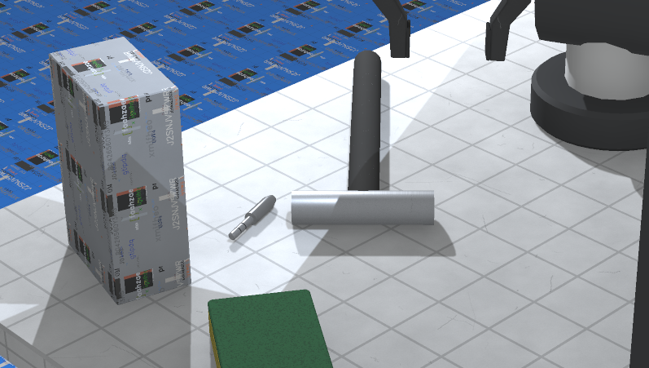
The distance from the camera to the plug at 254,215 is 1.36 meters.
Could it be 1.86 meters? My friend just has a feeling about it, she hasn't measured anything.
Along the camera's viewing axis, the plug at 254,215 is 1.36 meters out.
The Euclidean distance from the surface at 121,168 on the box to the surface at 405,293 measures 0.23 meters.
